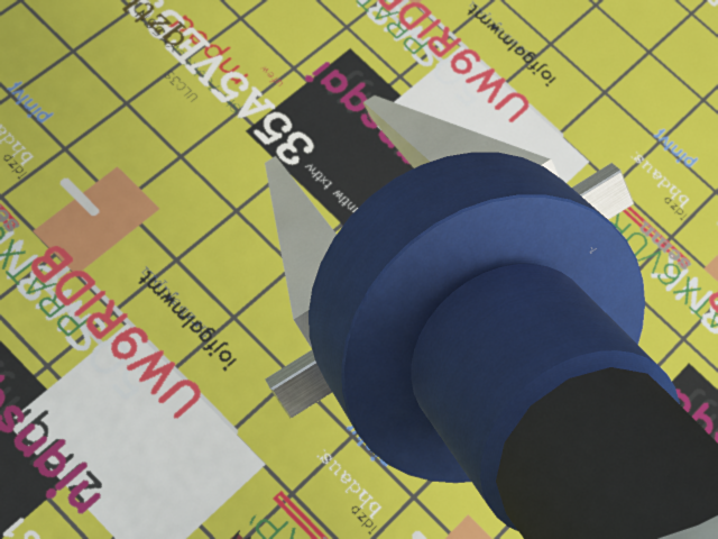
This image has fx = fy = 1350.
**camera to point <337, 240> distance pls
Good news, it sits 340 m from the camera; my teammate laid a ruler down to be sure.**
Roughly 345 millimetres. The 340 m figure must have the wrong number or unit.

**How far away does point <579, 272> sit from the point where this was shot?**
343 millimetres.

